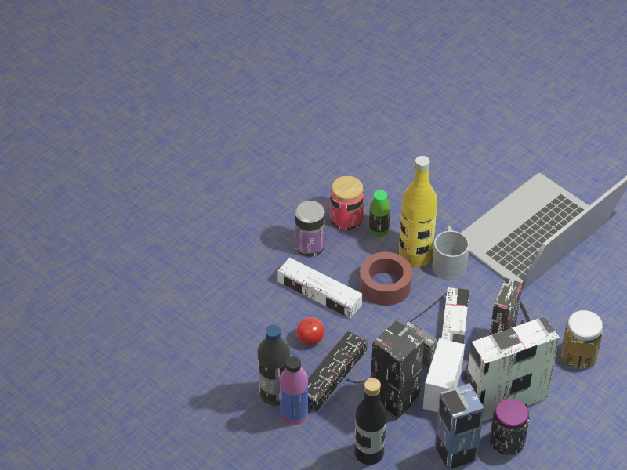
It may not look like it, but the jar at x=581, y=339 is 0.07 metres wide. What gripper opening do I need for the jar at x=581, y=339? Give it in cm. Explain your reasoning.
Actual span = 7.0 cm (given)
Answer: 7.0 cm
